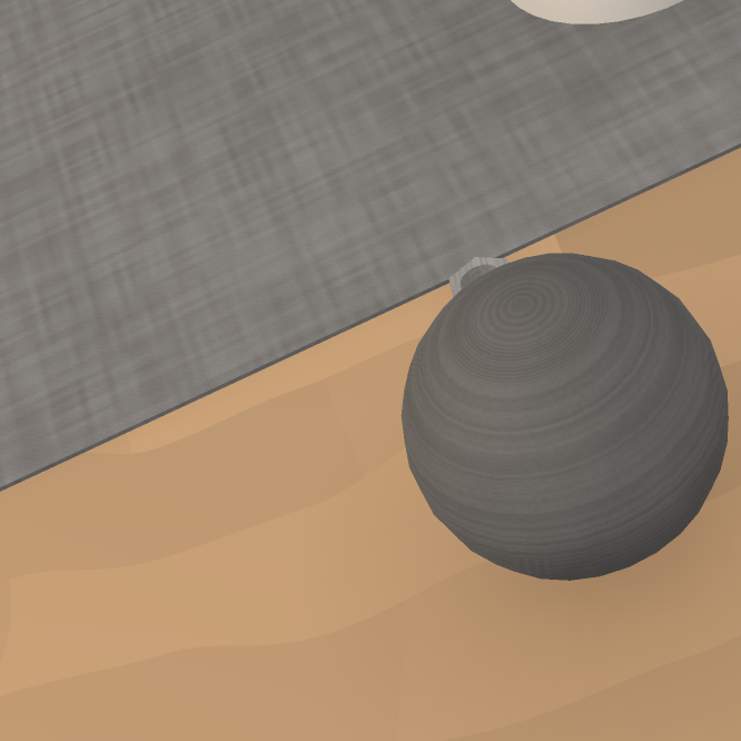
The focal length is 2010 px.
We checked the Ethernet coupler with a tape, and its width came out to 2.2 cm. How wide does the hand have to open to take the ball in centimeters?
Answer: 5.5 cm.
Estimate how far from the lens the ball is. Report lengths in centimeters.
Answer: 32.3 cm.
